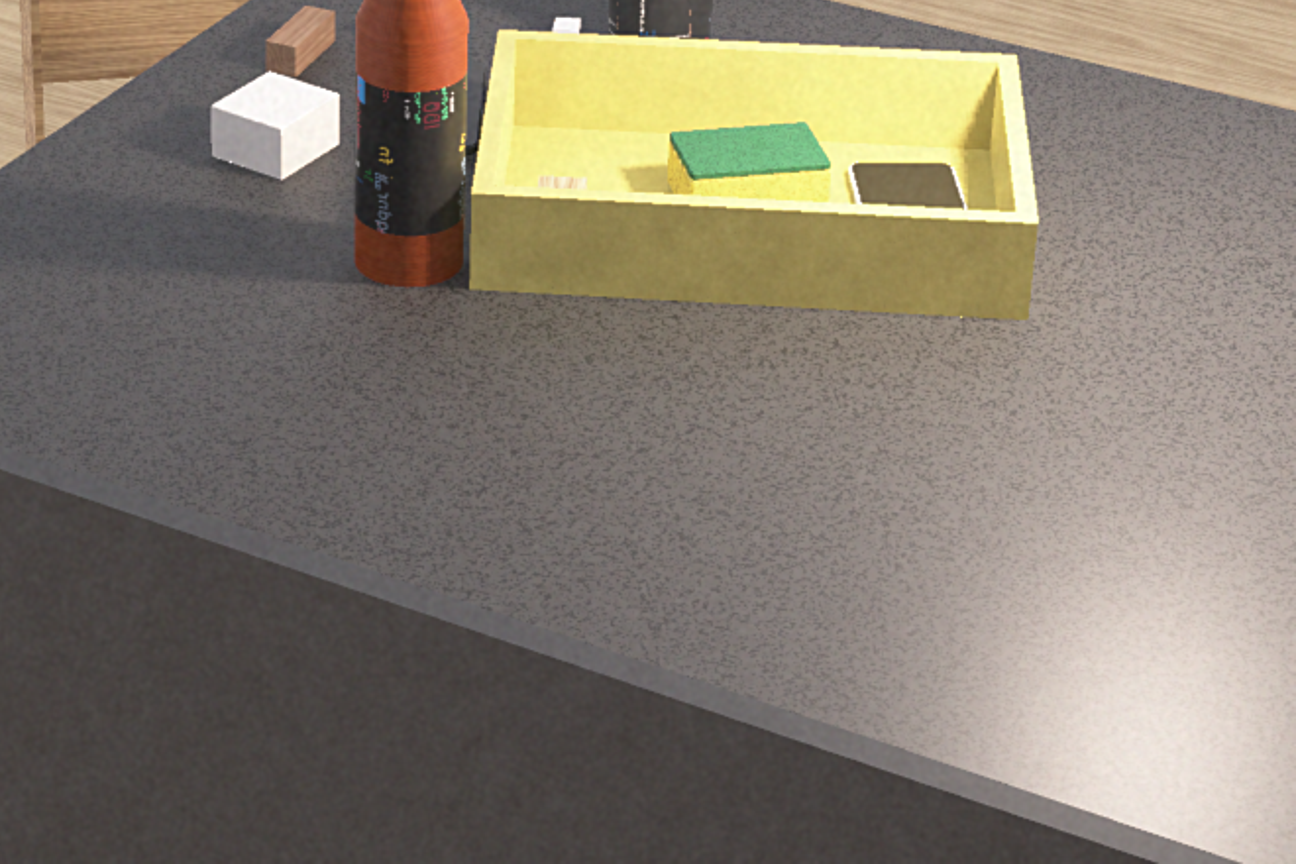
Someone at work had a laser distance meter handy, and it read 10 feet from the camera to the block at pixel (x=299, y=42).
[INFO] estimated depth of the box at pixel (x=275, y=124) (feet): 9
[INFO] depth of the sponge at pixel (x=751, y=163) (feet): 9
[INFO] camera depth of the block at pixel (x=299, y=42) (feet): 10
